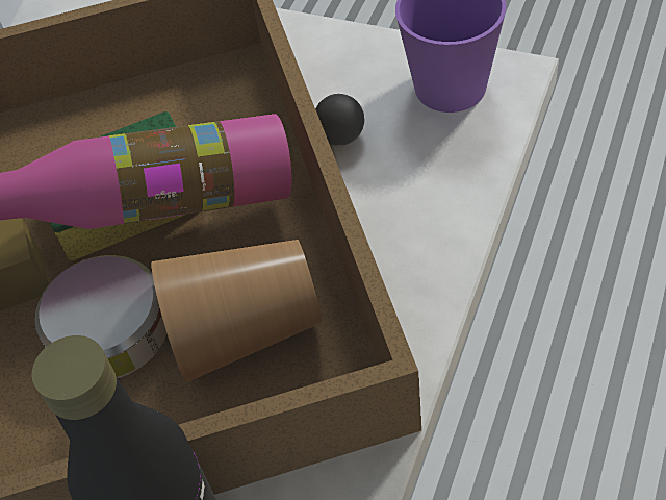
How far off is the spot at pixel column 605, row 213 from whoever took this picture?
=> 73.7 in
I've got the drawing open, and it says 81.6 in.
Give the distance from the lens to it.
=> 81.6 in
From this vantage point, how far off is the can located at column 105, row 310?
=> 28.4 in
